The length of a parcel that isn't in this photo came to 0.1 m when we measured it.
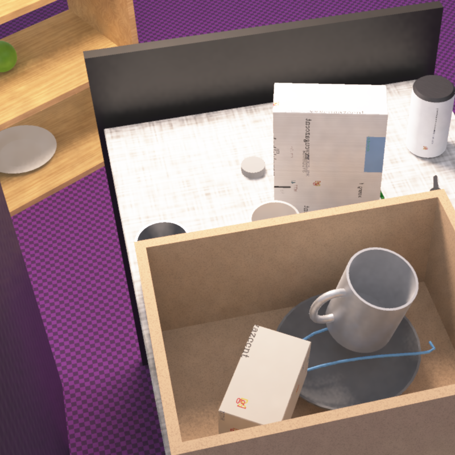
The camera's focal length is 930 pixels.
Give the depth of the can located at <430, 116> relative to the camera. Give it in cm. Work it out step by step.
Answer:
True size ≈ 6.4 cm
Edges: (409, 114), (450, 119)
Size in pixels = sqrt((450 - 409)^2 + (119 - 114)^2) = 41 px
Depth = focal length * true size / size in pixels = 930 * 6.4 / 41 = 145.2 cm
